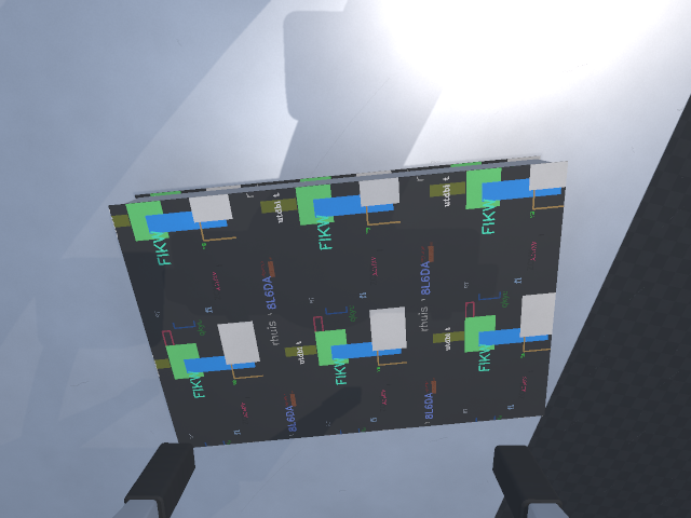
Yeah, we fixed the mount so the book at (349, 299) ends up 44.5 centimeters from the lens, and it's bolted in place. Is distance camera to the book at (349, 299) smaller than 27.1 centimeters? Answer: No.
